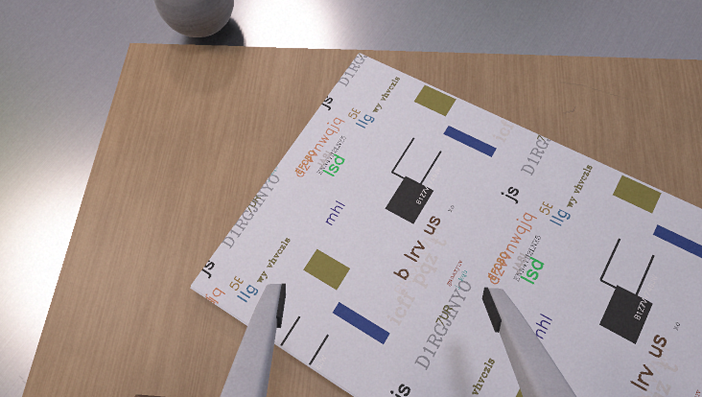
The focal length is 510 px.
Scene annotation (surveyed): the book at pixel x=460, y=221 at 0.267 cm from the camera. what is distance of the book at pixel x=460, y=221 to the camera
Roughly 0.267 meters. The 0.267 cm figure must have the wrong number or unit.
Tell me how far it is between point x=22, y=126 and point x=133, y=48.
0.085 meters.
